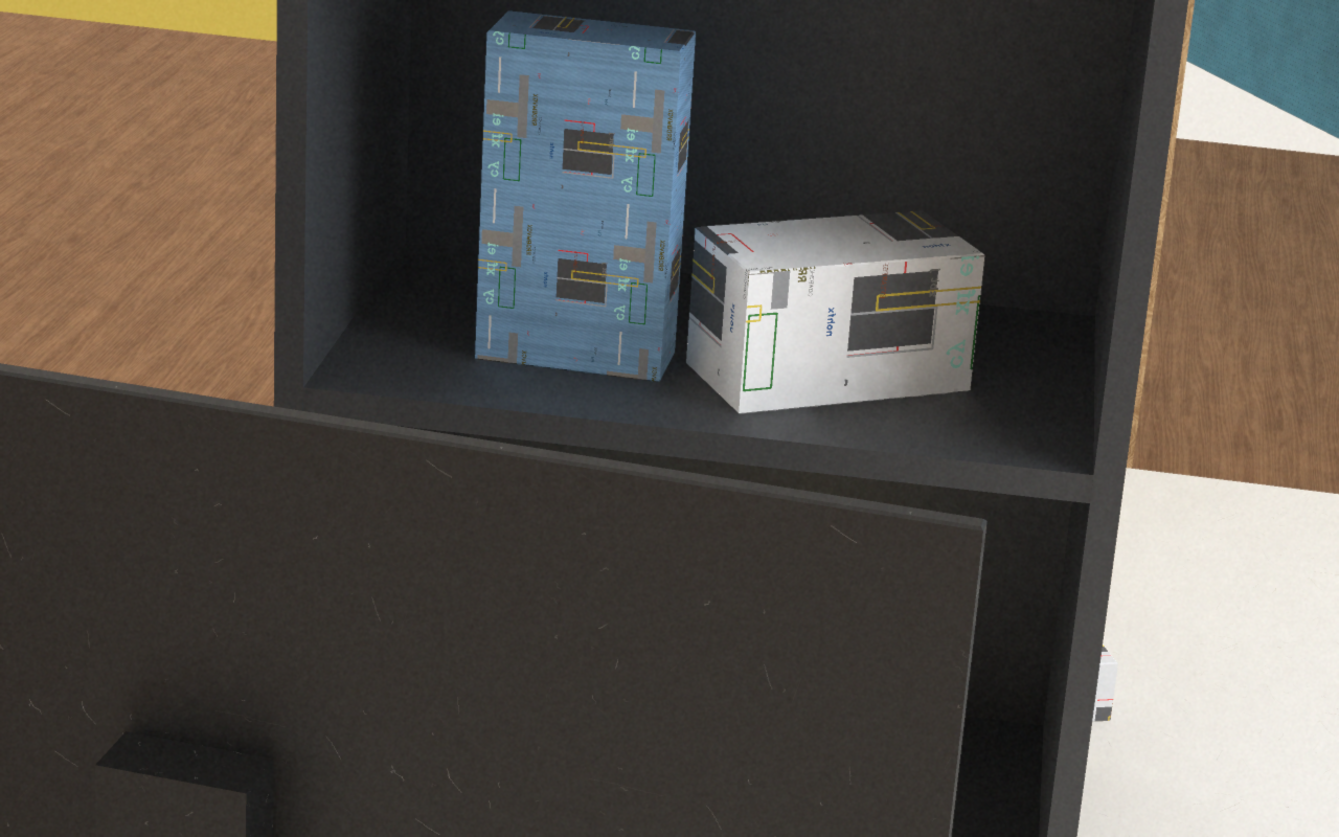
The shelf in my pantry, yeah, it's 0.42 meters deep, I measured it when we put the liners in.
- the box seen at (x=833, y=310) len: 0.14 meters
